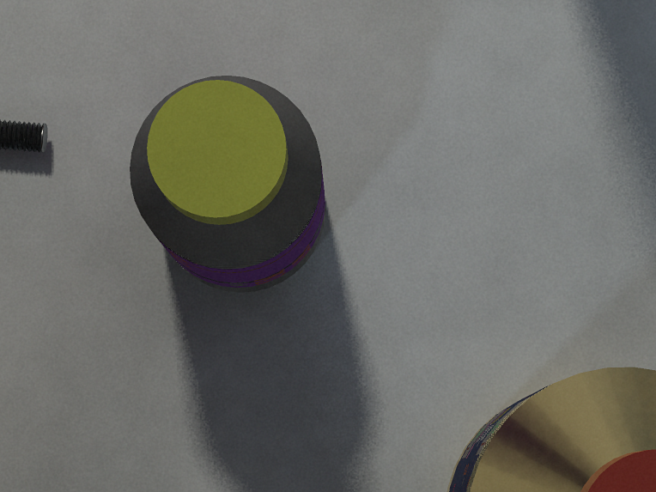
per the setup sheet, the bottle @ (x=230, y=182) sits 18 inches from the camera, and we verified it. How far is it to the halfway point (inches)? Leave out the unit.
9
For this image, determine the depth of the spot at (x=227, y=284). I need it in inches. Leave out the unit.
21
